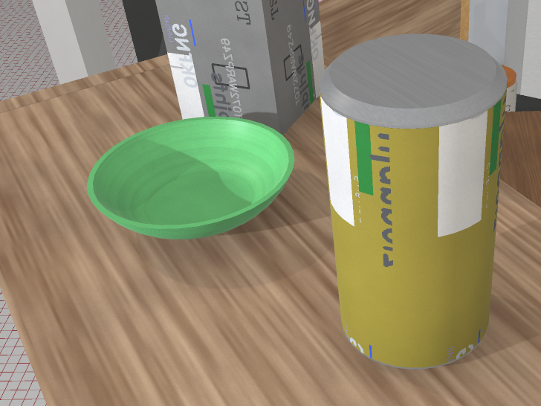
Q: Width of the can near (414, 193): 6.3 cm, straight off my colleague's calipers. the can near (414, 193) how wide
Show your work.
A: Physical size ≈ 6.3 cm (as stated)
No estimate is needed, so the answer is 6.3 cm.
